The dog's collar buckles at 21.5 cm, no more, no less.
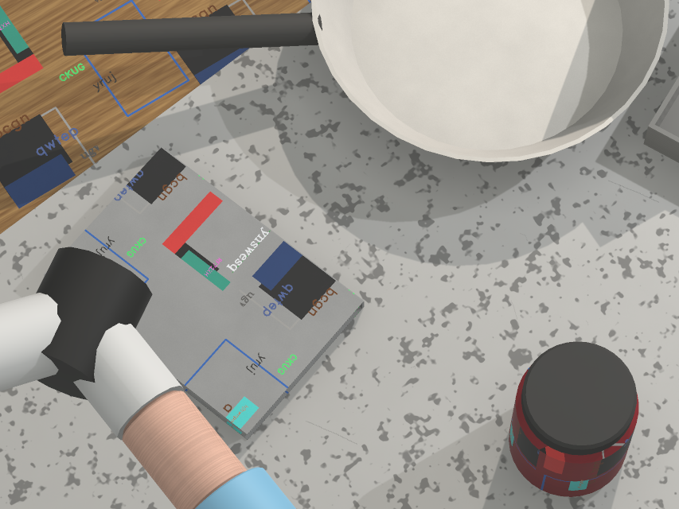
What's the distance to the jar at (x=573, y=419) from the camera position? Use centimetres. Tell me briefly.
Its depth is about 173 cm.

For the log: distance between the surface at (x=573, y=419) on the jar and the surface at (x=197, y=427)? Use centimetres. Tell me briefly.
Around 24 cm, point to point.

